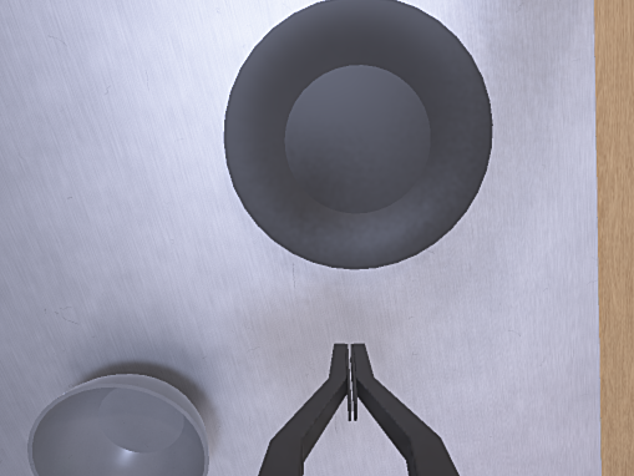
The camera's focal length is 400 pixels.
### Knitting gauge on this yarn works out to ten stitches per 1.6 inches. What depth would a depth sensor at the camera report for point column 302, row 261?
The depth is 11.6 inches.

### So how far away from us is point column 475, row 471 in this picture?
Its depth is about 14.1 inches.

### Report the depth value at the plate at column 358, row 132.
Approximately 10.3 inches.

